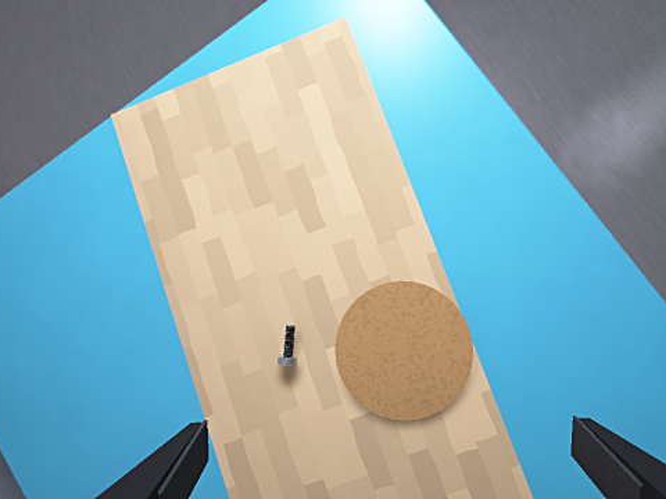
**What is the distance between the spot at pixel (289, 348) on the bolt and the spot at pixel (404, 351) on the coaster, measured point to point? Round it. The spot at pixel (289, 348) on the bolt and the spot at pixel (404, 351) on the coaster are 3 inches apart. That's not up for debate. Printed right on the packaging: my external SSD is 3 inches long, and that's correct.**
3 inches

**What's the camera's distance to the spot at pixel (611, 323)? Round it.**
12 inches

